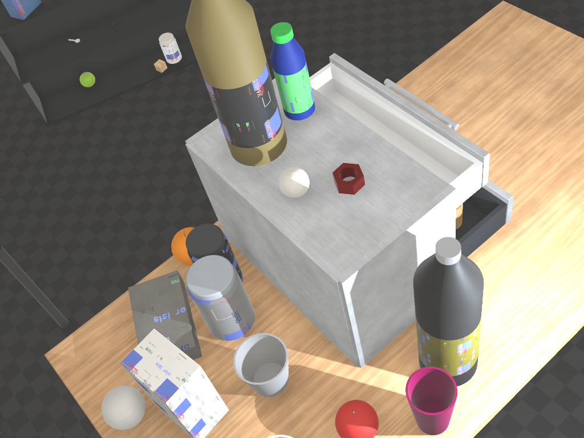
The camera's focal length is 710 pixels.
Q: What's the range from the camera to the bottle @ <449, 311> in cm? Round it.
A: ~88 centimetres
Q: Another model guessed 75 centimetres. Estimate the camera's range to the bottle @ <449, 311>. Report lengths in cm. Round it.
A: ~88 centimetres
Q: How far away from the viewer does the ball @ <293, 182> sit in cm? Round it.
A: ~97 centimetres
